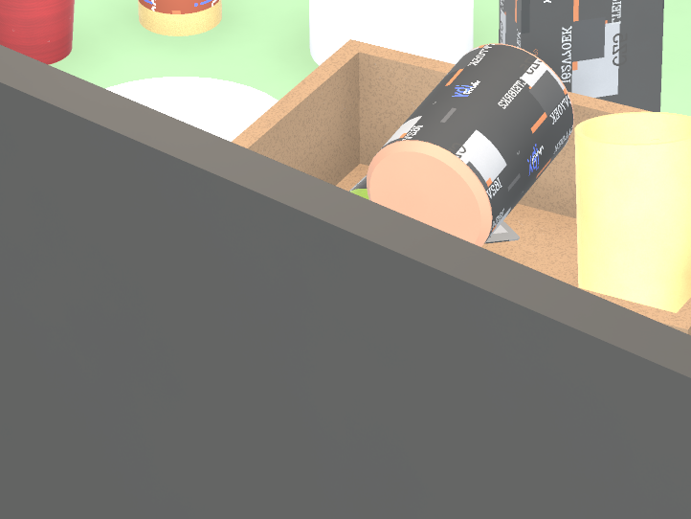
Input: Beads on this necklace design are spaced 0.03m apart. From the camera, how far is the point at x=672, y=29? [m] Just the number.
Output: 2.44
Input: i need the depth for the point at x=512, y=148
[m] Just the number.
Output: 2.11
